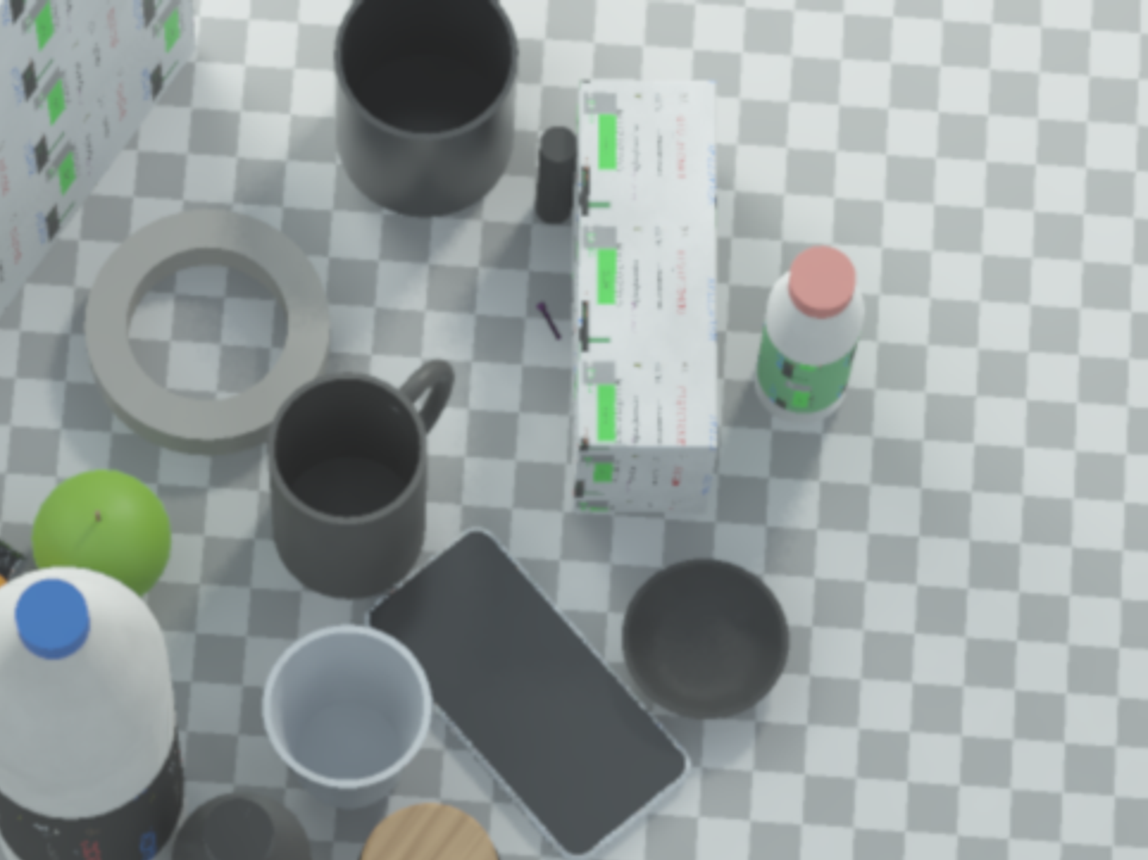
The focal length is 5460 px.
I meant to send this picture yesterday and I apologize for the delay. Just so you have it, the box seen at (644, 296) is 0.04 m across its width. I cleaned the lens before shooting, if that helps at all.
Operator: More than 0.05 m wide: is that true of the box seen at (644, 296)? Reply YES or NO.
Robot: NO
